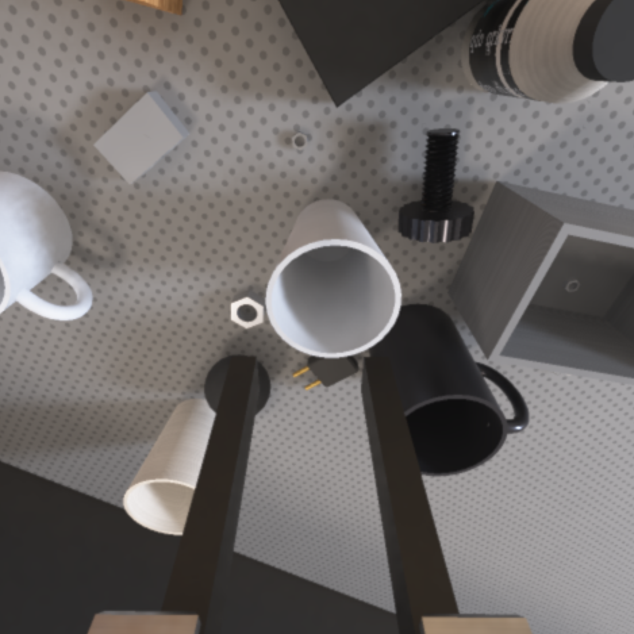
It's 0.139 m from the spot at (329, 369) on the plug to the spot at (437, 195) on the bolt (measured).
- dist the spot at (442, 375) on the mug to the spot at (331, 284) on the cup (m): 0.079
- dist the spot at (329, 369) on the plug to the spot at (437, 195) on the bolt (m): 0.139
